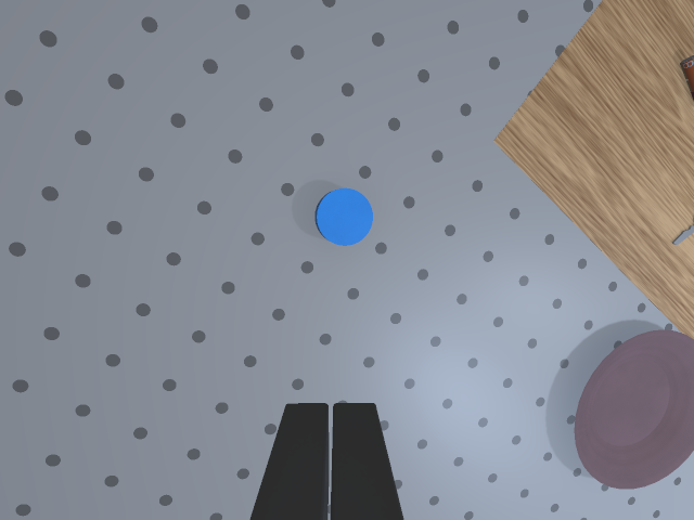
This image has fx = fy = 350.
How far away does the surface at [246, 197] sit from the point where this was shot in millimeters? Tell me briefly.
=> 293 mm, roughly.
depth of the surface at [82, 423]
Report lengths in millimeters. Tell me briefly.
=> Roughly 292 mm from the viewpoint.
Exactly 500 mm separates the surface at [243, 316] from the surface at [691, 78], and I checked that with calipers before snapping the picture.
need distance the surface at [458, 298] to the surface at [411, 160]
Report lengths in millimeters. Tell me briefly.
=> Straight line: 141 mm.
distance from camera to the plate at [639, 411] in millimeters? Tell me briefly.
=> It's 408 mm away.
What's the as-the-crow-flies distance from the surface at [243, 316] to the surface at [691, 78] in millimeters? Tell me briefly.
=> Using the given value, 500 mm.
